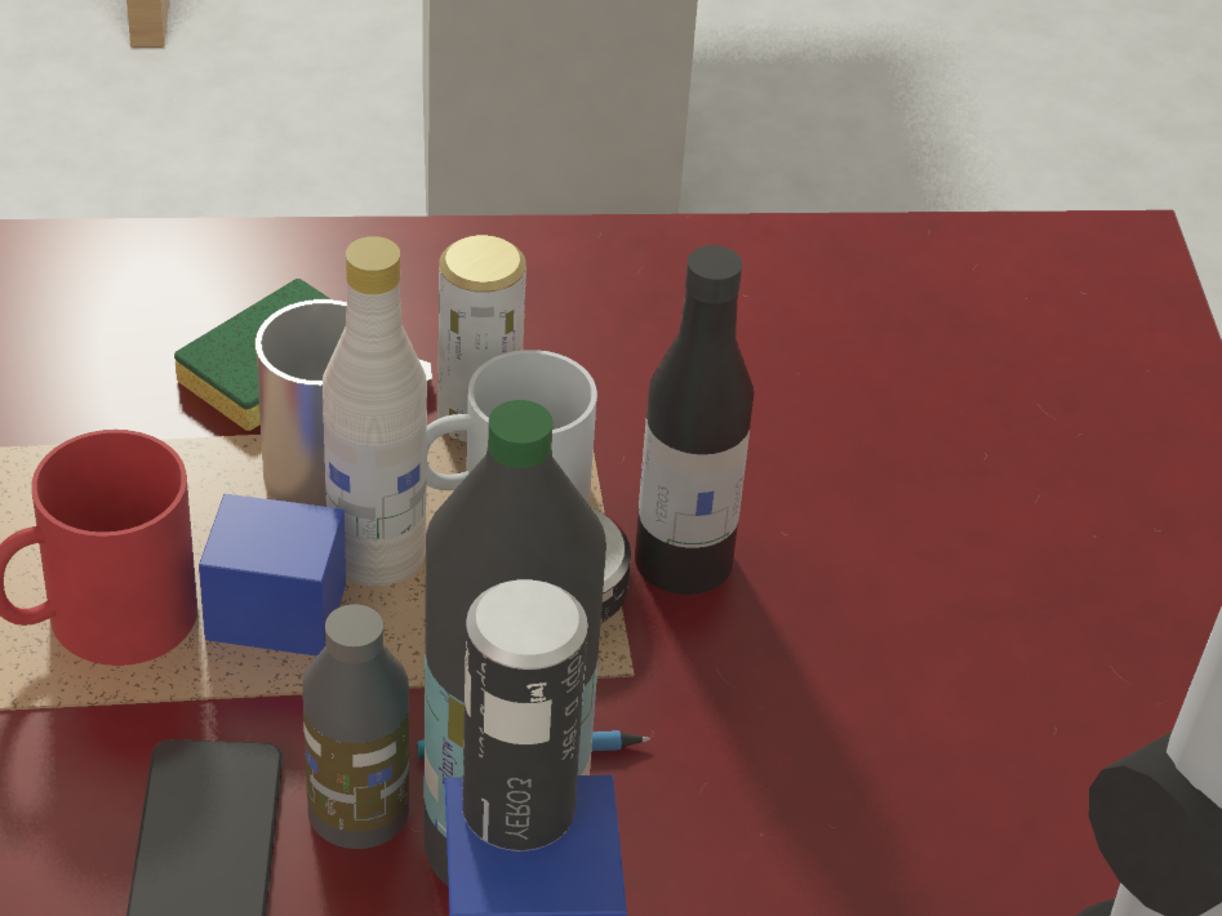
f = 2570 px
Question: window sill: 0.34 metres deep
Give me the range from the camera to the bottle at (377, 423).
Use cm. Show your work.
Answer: True size ~ 5.9 cm
Opposite edges: (323, 410), (426, 410)
Apparent size = 426 - 323 = 103 px
Distance = focal length * true size / apparent size = 2570 * 5.9 / 103 = 147.2 cm
